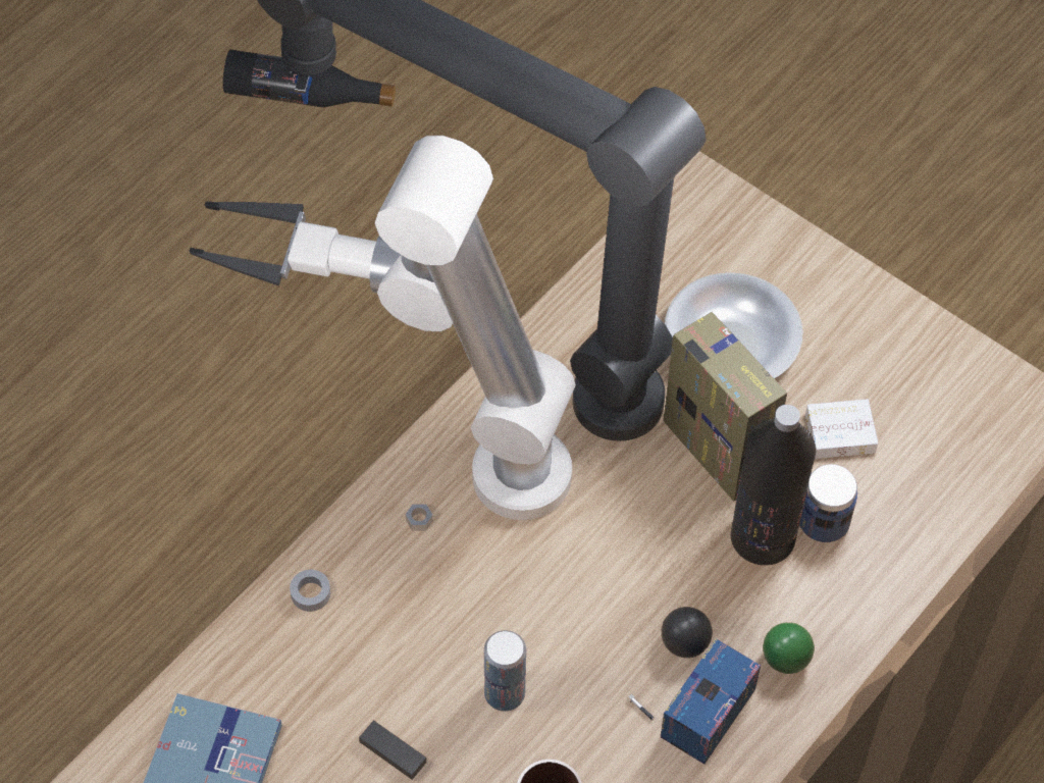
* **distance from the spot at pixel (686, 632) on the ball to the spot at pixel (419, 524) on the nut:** 40 cm.
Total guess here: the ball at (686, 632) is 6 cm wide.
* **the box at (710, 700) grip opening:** 8 cm.
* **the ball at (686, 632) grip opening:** 7 cm.
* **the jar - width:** 6 cm.
